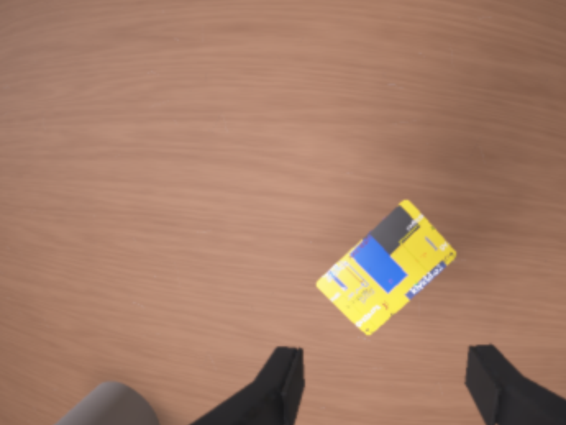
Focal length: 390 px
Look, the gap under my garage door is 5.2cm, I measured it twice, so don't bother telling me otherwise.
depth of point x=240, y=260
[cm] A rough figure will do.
27
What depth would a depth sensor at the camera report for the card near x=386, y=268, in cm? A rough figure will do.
25
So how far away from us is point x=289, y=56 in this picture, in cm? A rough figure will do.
25
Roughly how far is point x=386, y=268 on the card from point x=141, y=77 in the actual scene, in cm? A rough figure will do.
23
